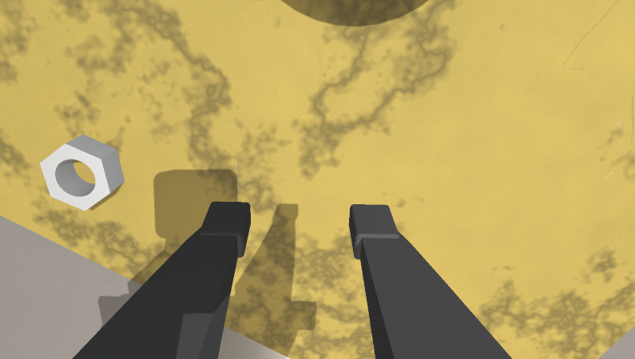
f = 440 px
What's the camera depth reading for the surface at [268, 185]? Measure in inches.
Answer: Roughly 9.3 inches
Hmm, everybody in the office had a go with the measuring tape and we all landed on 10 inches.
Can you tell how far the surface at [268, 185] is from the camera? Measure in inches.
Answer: 10 inches
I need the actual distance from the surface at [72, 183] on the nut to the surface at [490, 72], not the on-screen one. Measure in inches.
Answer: Roughly 9.4 inches
